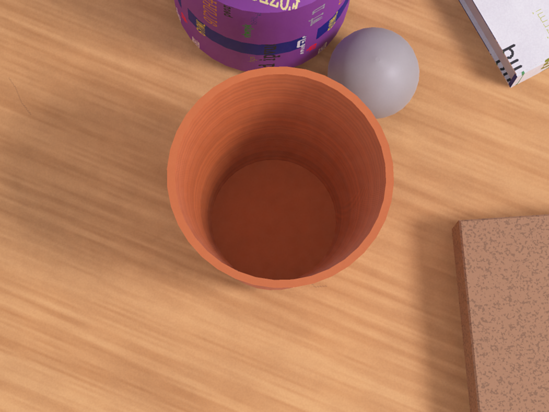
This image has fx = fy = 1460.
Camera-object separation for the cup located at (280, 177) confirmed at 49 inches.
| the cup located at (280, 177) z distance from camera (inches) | 49 |
